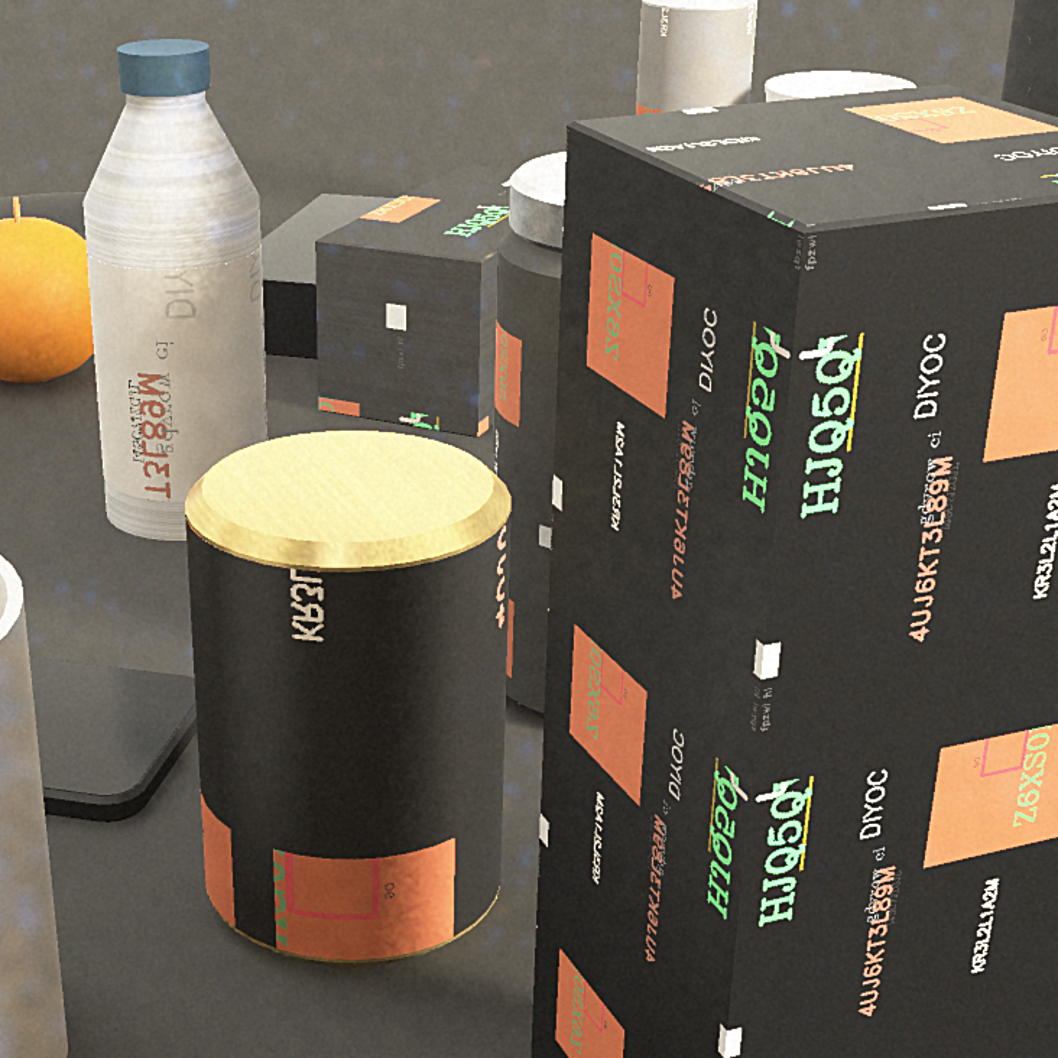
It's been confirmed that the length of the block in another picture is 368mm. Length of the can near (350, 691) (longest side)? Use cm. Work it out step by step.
Depth ≈ 45.8 cm
Opposite edges: (348, 431), (348, 966)
Apparent span = 966 - 431 = 535 px
Focal length ≈ 1940 px
Real span = depth × apparent span / focal length = 45.8 × 535 / 1940 = 12.6 cm
